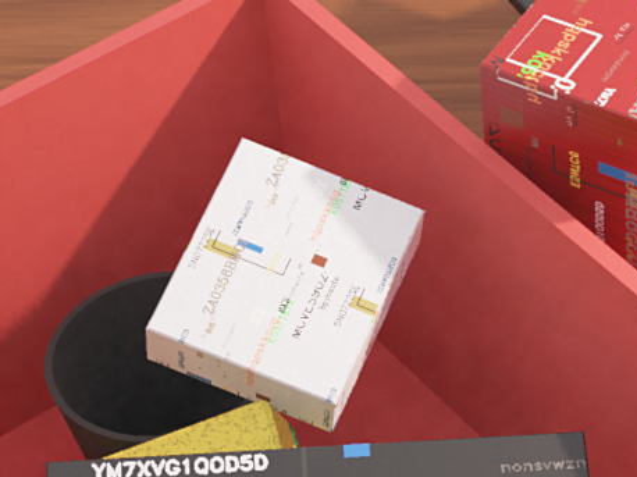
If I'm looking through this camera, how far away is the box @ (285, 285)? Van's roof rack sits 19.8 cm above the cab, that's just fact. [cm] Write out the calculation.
Physical size ≈ 7.6 cm
Endpoints: (191, 241), (379, 327)
Size in pixels = √((379 - 191)² + (327 - 241)²) = 207 px
Focal length ≈ 2630 px
Distance from the camera = focal length × physical size / size in pixels = 2630 × 7.6 / 207 = 96.6 cm
